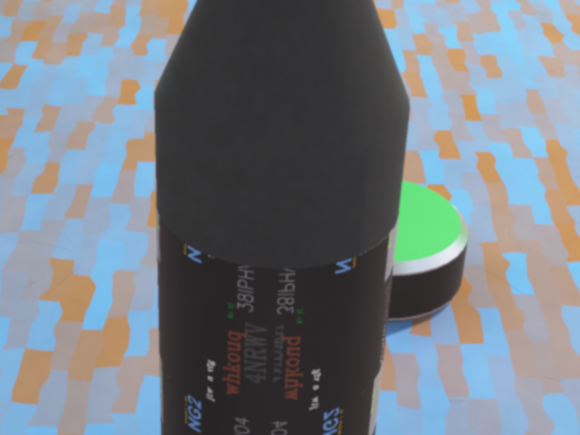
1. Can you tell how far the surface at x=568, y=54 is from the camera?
Roughly 83.7 cm.
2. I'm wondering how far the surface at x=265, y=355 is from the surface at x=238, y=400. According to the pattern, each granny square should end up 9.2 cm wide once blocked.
Roughly 2.1 cm.
